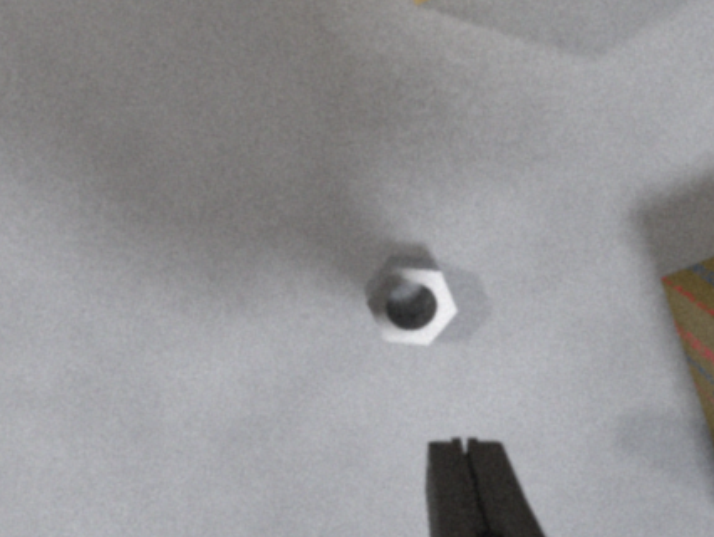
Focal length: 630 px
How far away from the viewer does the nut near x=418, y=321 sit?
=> 133 millimetres
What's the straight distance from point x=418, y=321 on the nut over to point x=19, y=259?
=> 84 millimetres
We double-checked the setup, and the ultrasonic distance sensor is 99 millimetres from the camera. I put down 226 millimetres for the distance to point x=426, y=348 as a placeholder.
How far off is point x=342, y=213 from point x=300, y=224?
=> 9 millimetres
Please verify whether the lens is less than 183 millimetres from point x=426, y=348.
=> yes
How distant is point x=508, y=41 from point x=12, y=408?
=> 132 millimetres
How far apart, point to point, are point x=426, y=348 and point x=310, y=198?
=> 42 millimetres
